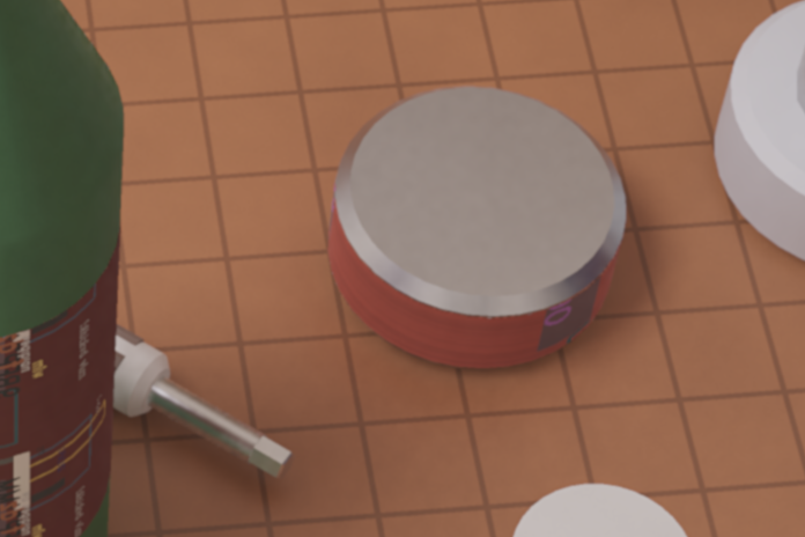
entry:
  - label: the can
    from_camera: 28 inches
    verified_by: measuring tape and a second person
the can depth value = 28 inches
